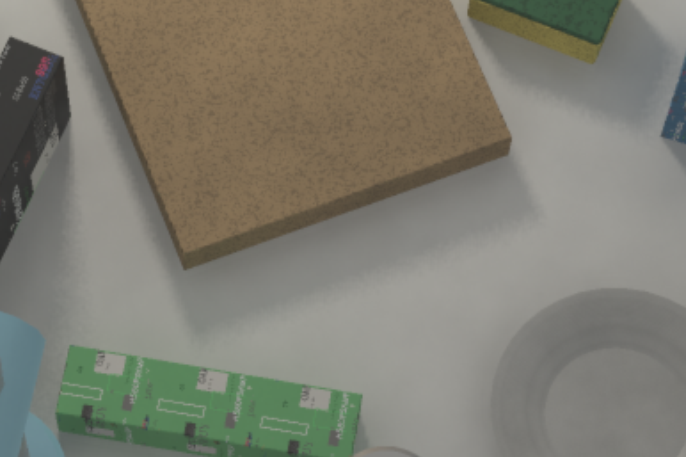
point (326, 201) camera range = 1.9 m.
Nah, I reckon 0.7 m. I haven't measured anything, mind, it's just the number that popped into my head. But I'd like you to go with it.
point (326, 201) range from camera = 1.9 m.
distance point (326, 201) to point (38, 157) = 0.2 m.
